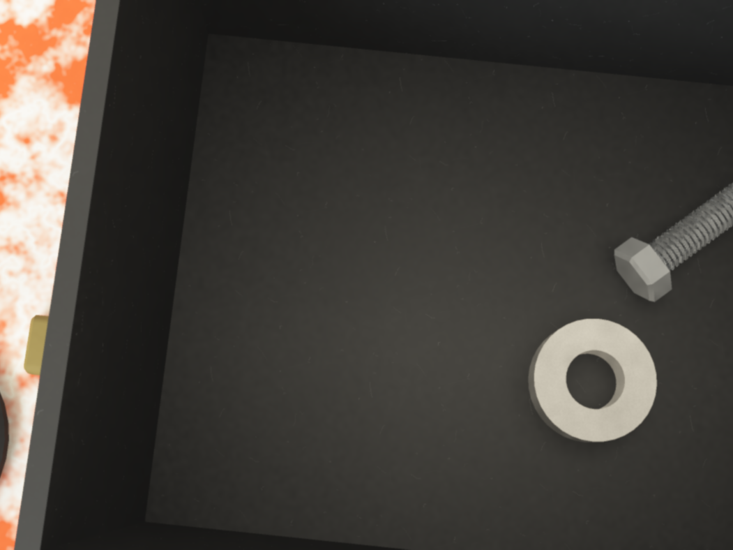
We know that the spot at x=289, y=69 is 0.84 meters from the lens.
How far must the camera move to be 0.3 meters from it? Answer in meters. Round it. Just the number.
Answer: 0.54
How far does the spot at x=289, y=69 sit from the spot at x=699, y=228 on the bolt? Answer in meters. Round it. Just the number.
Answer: 0.32
